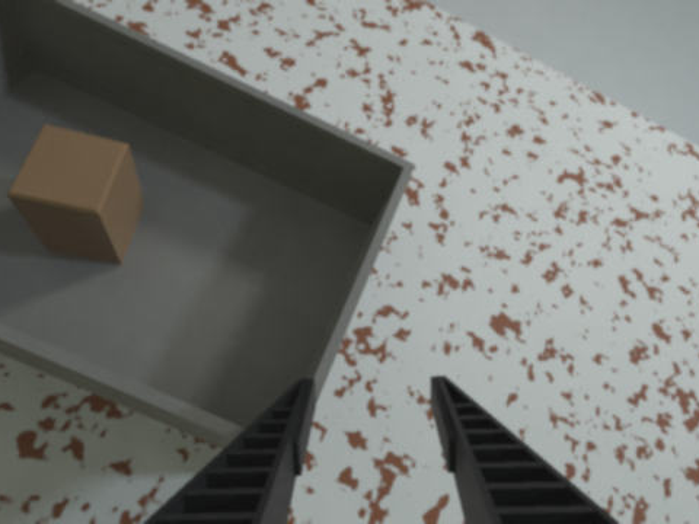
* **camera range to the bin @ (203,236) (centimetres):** 25.4
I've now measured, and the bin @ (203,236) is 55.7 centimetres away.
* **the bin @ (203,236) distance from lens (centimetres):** 55.7
